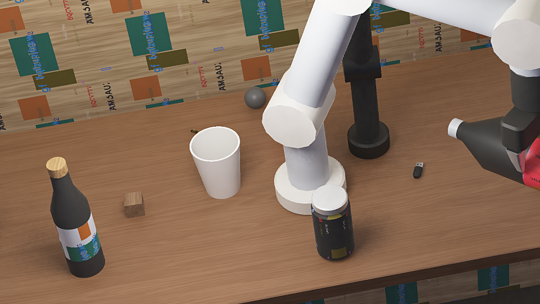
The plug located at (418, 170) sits 2.4 meters from the camera.
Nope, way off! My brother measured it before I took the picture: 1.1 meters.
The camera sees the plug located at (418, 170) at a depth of 1.1 meters.
